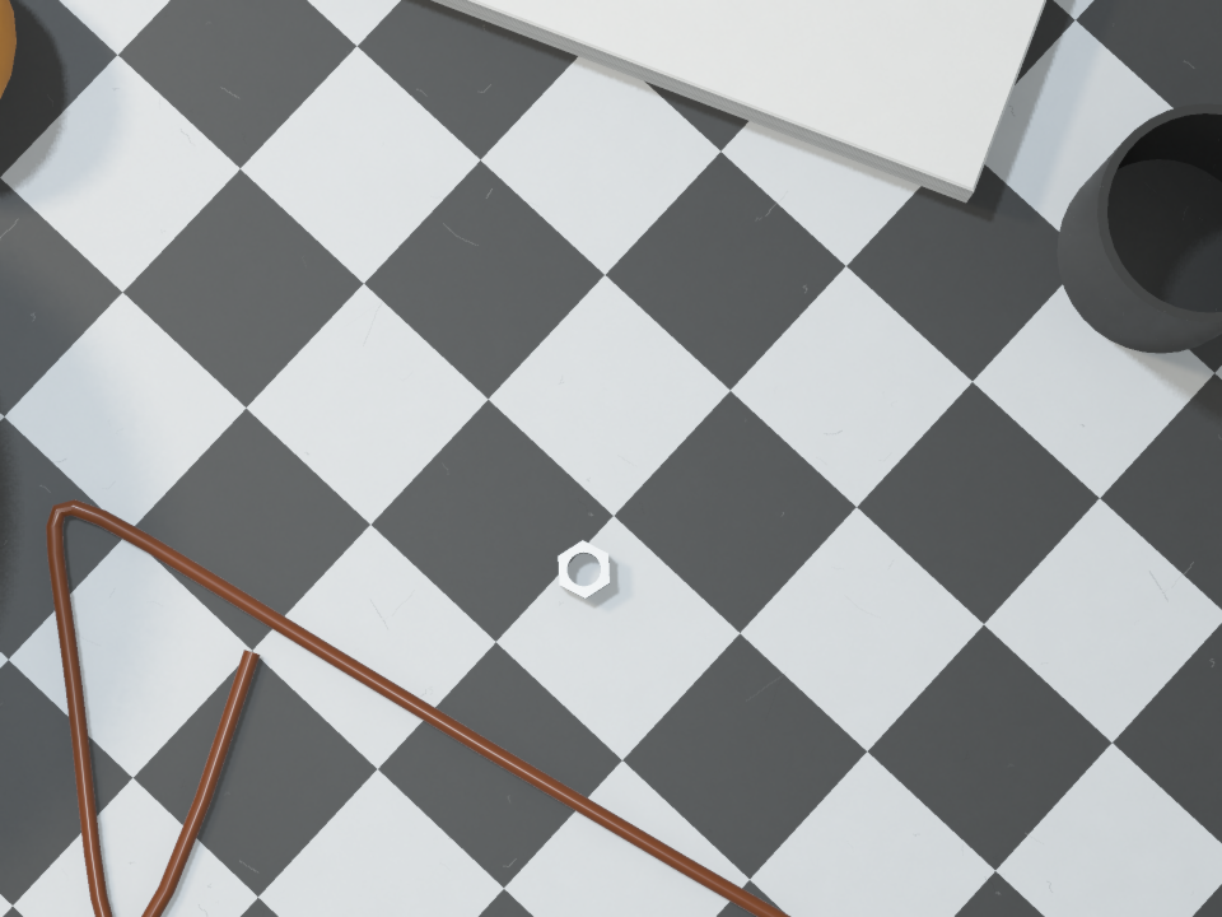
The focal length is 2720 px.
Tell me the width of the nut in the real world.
0.6in

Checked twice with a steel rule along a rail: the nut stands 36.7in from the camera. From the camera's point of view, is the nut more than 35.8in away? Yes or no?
yes

